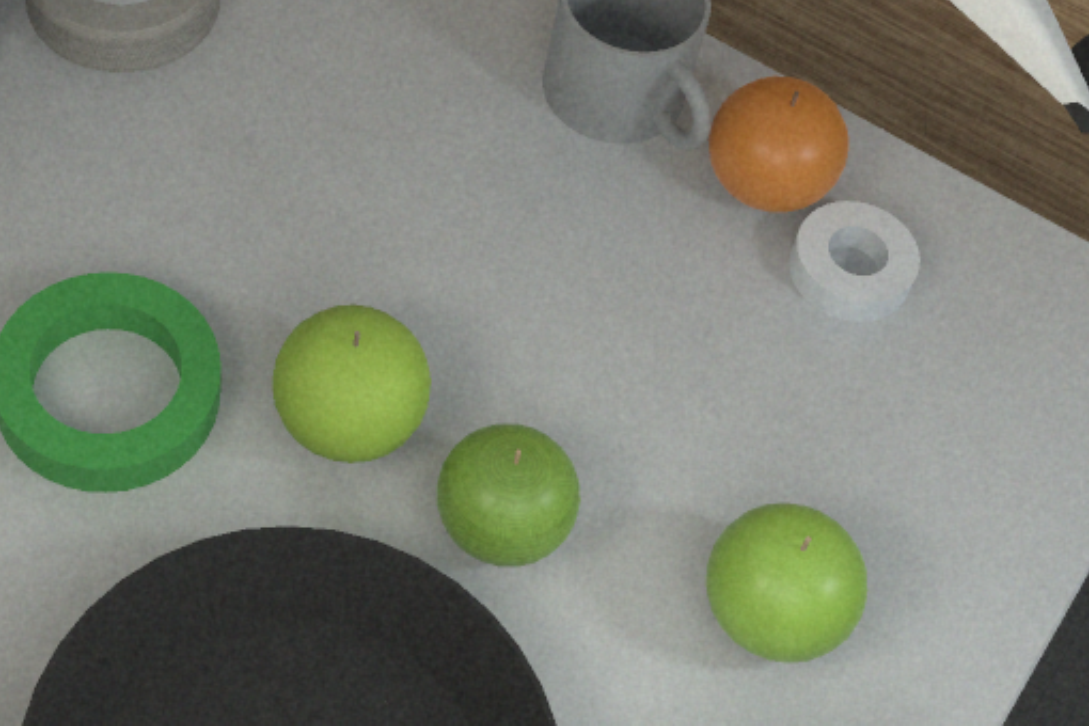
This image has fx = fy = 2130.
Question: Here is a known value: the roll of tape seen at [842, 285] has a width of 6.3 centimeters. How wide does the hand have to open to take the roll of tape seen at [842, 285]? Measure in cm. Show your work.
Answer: True size: about 6.3 cm (as stated)
No estimate is needed, so the answer is 6.3 cm.
